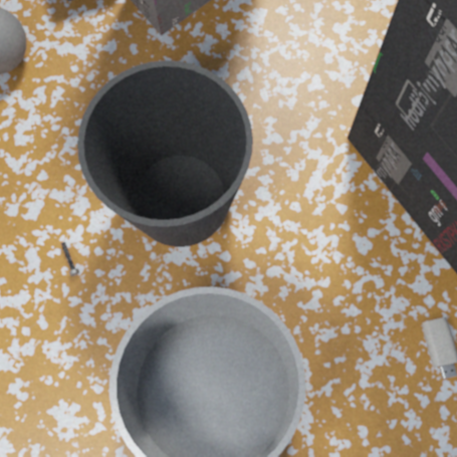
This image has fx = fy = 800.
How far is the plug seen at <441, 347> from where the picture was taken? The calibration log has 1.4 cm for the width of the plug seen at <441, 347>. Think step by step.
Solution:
True span = 1.4 cm (from the question)
Endpoints: (429, 352), (454, 345)
Span in the image = sqrt((454 - 429)**2 + (352 - 345)**2) = 26 px
Distance = focal length * true span / span in the image = 800 * 1.4 / 26 = 43.1 cm
